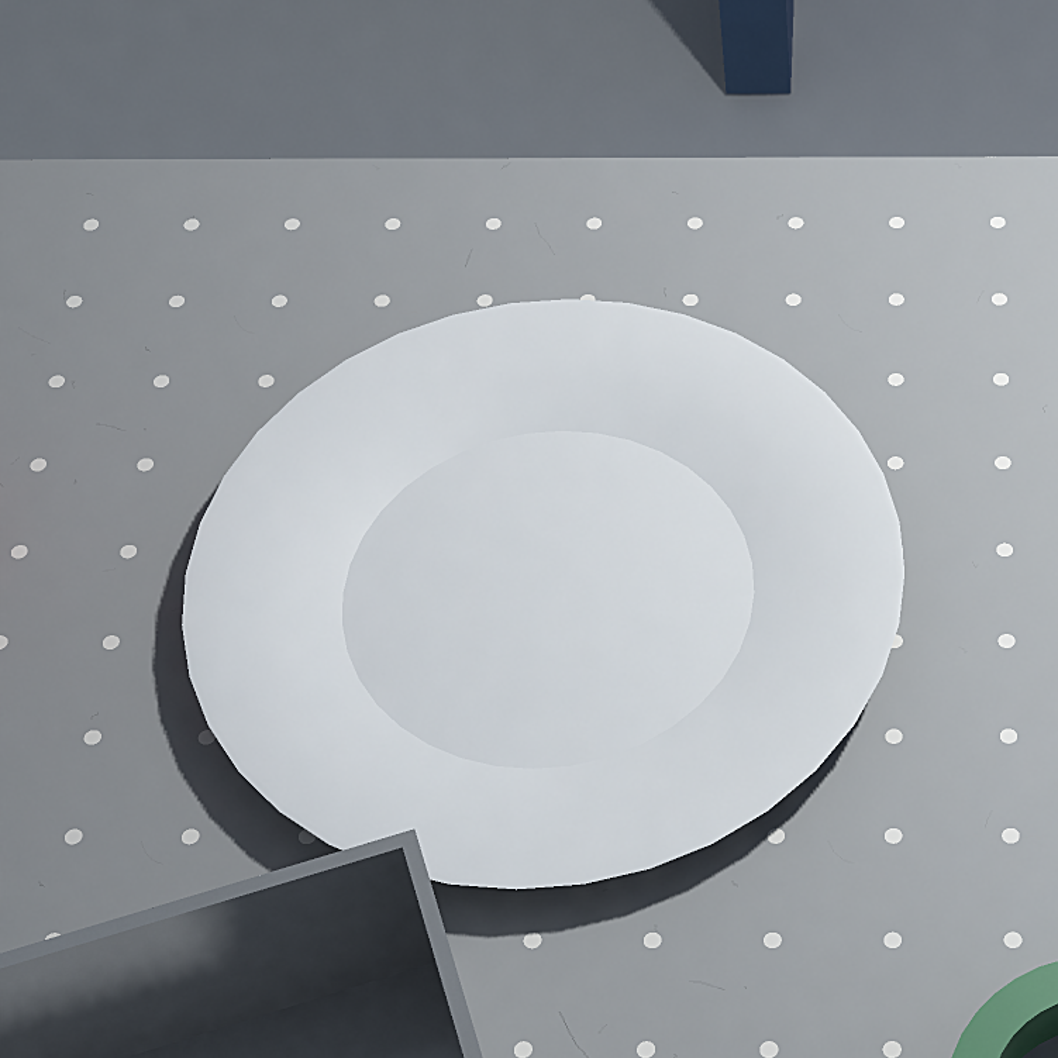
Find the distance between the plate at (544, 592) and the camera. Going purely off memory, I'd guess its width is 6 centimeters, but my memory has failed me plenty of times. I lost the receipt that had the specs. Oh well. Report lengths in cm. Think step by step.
Actual span: about 26.3 cm
Edges: (182, 624), (903, 564)
Apparent span = sqrt((903 - 182)^2 + (624 - 564)^2) = 723 px
Focal length: about 2960 px
Distance = focal length * actual span / apparent span = 2960 * 26.3 / 723 = 107.7 cm
